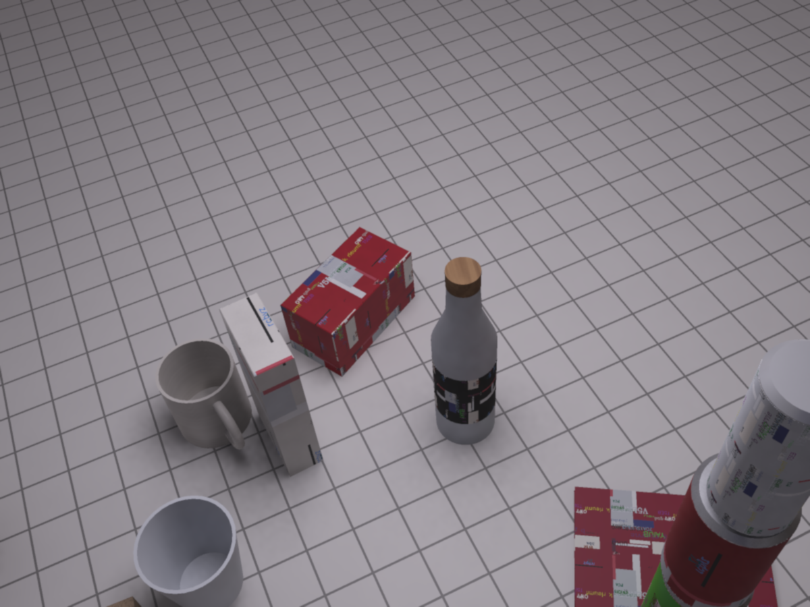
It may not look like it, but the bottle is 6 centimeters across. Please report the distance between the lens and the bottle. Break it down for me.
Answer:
True span = 6.0 cm, as given
Opposite edges: (431, 351), (497, 351)
Span in the image = 497 - 431 = 66 px
Focal length ≈ 840 px
Distance from the camera = focal length × true span / span in the image = 840 × 6.0 / 66 = 76.4 cm
